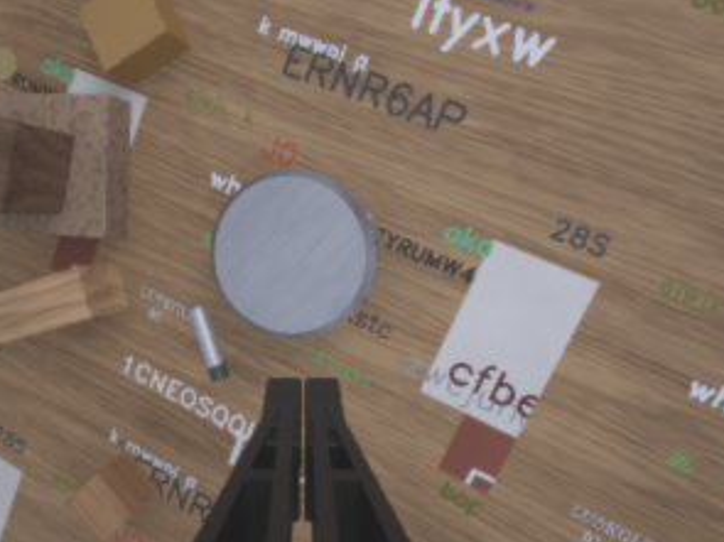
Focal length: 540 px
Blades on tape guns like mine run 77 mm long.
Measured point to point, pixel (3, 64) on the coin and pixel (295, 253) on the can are 232 mm apart.
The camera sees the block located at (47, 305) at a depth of 277 mm.
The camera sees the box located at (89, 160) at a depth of 282 mm.
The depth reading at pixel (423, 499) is 296 mm.
